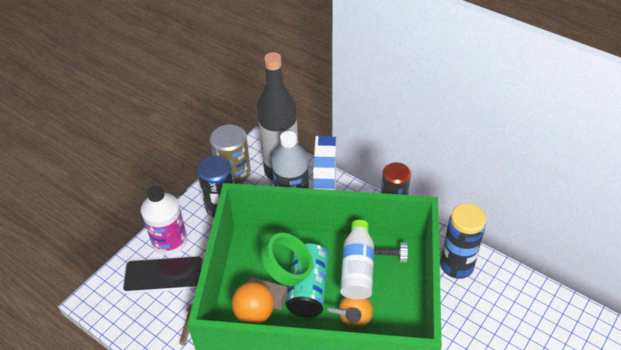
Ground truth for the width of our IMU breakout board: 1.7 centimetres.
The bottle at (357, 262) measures 5.1 centimetres across.
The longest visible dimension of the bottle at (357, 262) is 14.1 centimetres.
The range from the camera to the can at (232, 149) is 136.1 centimetres.
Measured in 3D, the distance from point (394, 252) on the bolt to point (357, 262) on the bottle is 14.9 centimetres.
